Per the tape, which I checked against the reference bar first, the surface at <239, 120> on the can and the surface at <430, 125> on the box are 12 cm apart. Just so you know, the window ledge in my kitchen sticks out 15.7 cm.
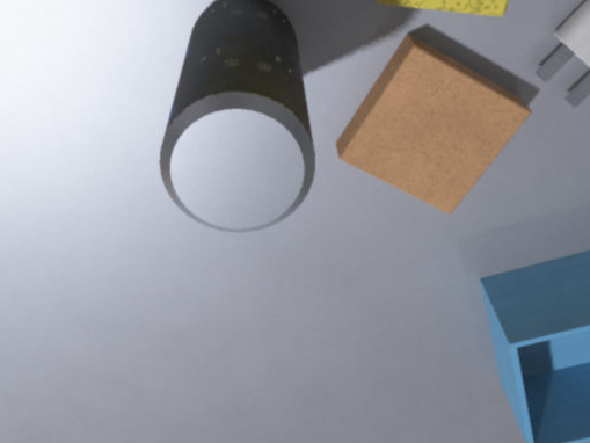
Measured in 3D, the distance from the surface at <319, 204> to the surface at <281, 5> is 8.7 cm.
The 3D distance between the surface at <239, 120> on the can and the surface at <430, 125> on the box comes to 12 cm.
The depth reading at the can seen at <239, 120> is 17.6 cm.
